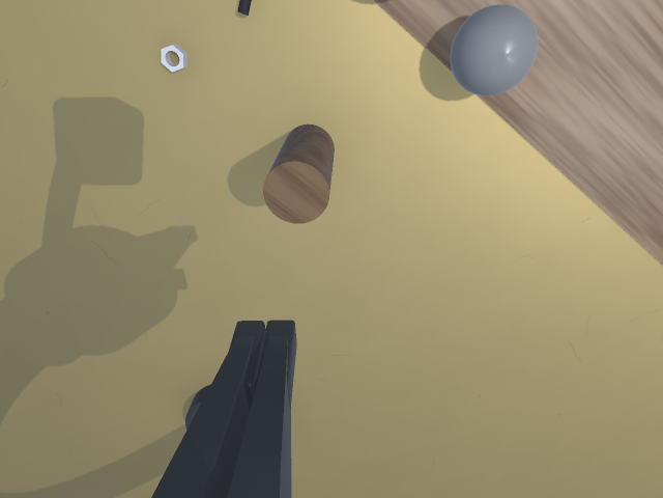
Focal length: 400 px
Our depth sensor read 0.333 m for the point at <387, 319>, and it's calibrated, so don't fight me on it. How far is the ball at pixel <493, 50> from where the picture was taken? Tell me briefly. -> The camera is separated from the ball at pixel <493, 50> by 0.192 m.
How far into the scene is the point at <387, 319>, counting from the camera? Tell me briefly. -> The point at <387, 319> sits 0.333 m from the camera.
